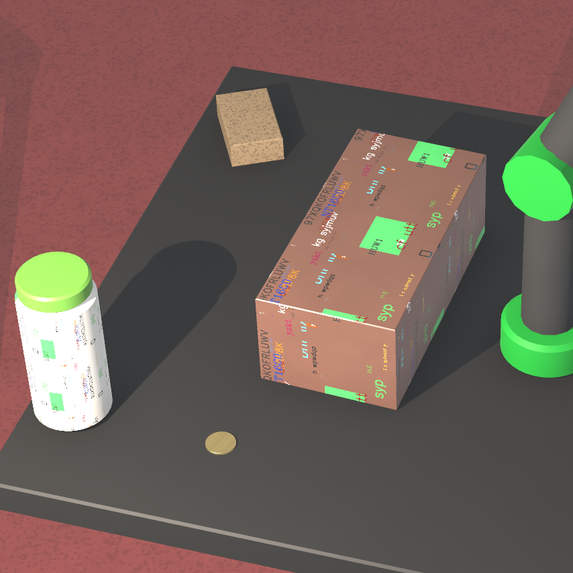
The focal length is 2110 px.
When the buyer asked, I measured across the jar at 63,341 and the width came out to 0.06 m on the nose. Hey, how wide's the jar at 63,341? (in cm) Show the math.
Real size = 6.0 cm (given)
No estimate is needed, so the answer is 6.0 cm.
